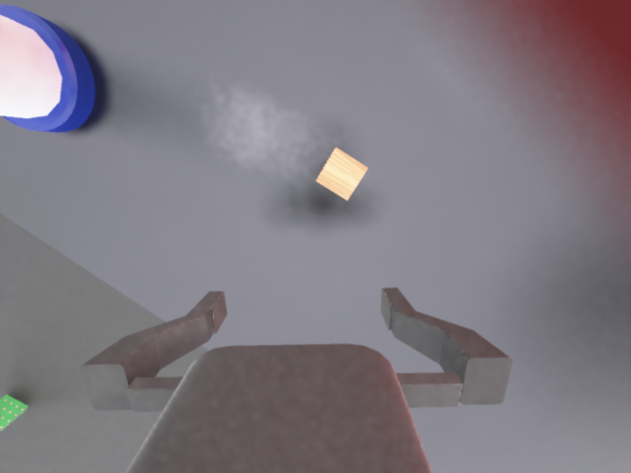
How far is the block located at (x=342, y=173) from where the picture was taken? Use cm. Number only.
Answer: 21.2
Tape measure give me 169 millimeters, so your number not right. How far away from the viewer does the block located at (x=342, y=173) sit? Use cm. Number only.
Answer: 16.9
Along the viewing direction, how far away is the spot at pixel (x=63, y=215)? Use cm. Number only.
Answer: 21.4
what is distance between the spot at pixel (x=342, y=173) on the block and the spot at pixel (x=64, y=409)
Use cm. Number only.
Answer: 159.5
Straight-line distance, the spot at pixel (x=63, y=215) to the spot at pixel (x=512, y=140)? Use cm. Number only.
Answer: 34.8
